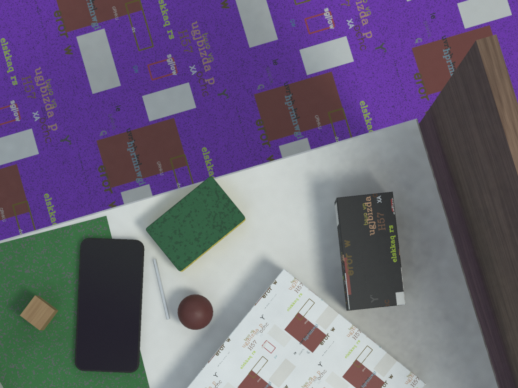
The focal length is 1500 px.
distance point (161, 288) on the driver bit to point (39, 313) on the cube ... 0.15 meters
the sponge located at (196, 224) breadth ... 0.07 meters
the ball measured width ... 0.04 meters
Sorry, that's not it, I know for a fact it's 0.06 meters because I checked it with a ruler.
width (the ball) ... 0.06 meters
